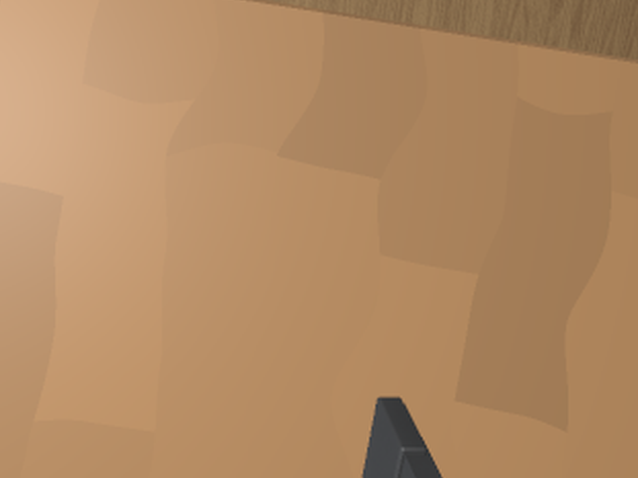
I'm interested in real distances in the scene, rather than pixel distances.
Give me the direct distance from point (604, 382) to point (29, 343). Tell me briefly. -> Looks like 7.4 inches.
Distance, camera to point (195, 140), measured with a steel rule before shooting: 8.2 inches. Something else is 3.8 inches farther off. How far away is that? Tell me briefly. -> Going by the figure you gave, it's 12 inches.
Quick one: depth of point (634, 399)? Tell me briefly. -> The depth is 9.2 inches.
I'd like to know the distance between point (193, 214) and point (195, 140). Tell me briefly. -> 1 inch
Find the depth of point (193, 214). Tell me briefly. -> Depth: 8.2 inches.
